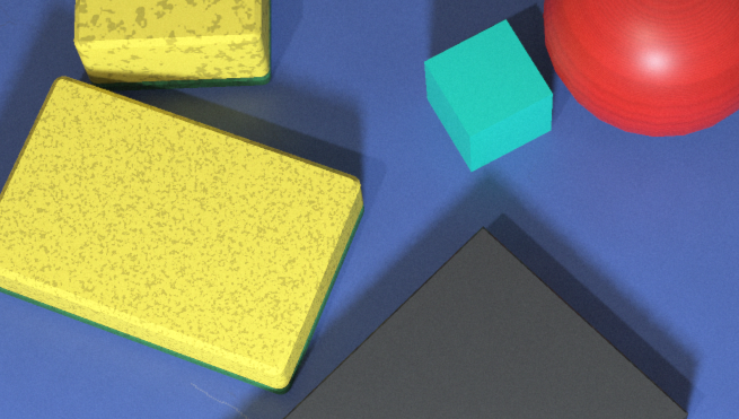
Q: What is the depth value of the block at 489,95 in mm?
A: ~726 mm.
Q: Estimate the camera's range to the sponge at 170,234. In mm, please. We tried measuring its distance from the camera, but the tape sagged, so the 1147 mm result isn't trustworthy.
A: ~721 mm.
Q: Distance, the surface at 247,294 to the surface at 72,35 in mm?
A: ~126 mm.
